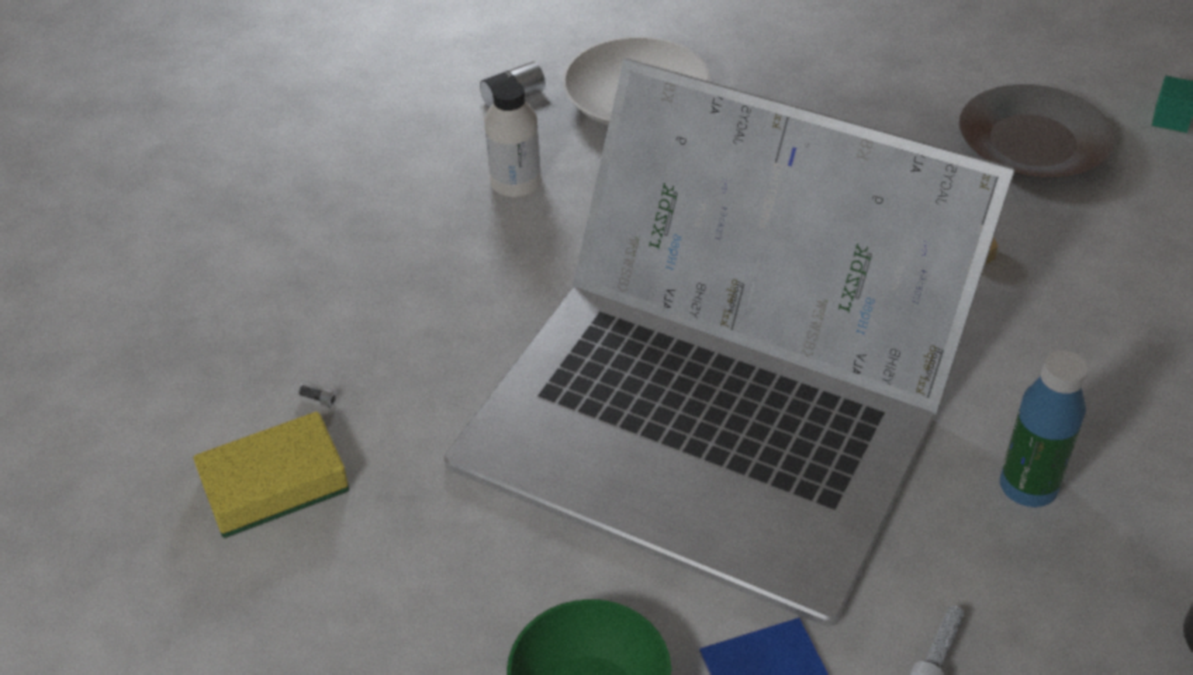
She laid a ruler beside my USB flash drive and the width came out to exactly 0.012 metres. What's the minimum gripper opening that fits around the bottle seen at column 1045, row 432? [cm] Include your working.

Depth ≈ 105.5 cm
Edges: (1015, 419), (1076, 437)
Span in pixels = sqrt((1076 - 1015)^2 + (437 - 419)^2) = 64 px
Focal length ≈ 1430 px
Actual span = depth * span in pixels / focal length = 105.5 * 64 / 1430 = 4.7 cm
